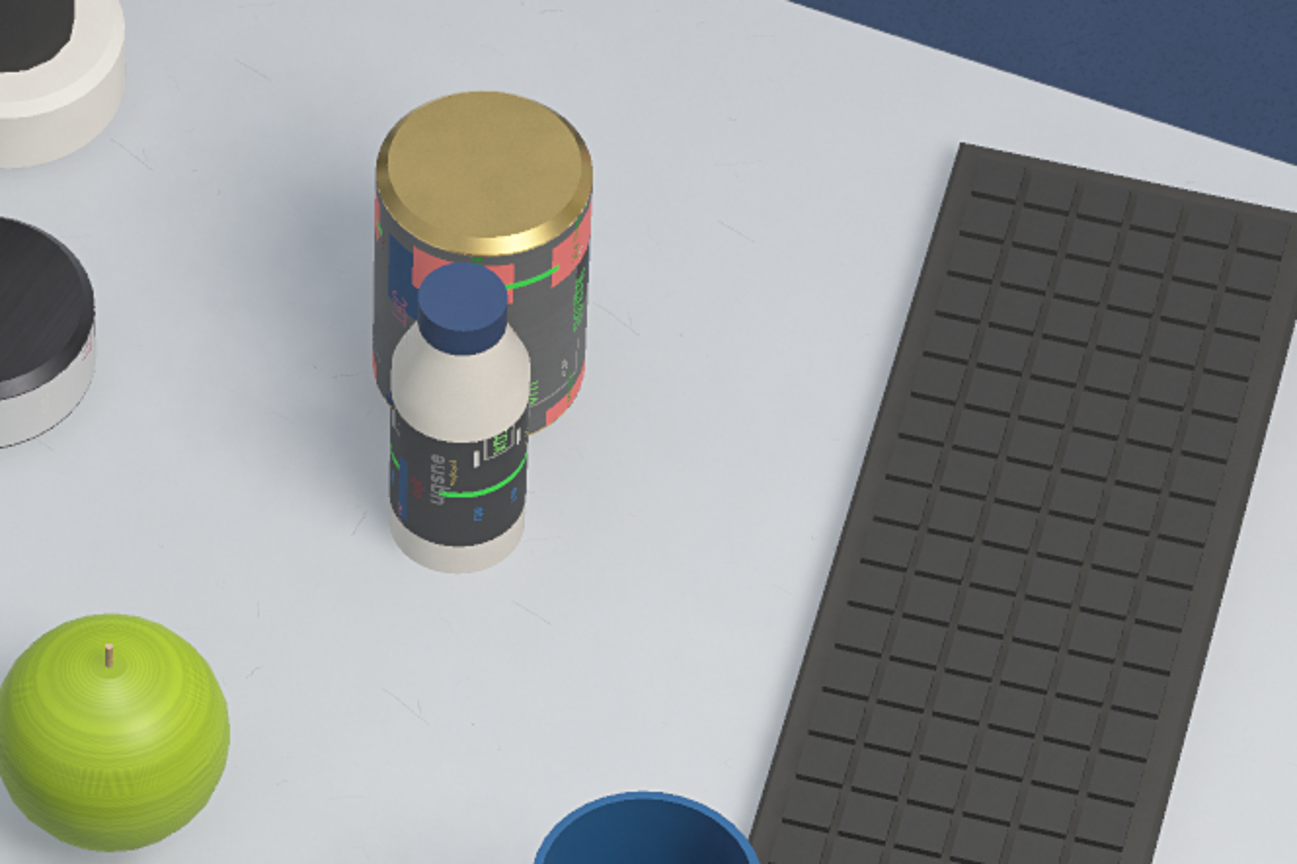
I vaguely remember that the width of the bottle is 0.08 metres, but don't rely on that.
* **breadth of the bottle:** 0.05 metres
